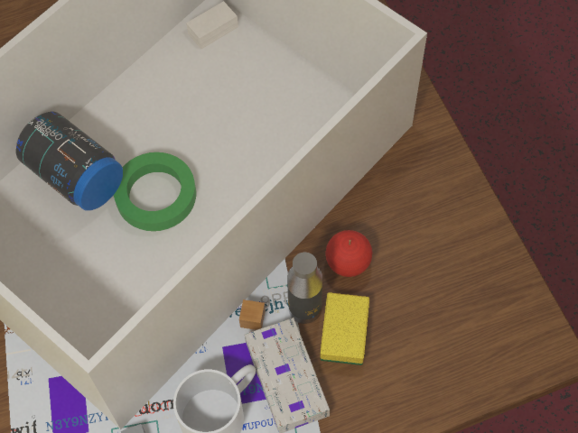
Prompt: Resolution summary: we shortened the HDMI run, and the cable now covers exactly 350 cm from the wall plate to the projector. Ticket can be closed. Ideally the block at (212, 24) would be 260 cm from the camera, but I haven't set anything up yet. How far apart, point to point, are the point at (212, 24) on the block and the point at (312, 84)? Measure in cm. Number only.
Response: 17.9

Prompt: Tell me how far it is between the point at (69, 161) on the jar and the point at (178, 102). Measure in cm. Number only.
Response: 22.8

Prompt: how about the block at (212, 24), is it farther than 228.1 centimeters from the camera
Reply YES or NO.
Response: NO.

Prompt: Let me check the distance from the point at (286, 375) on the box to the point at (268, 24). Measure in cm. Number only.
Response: 56.2

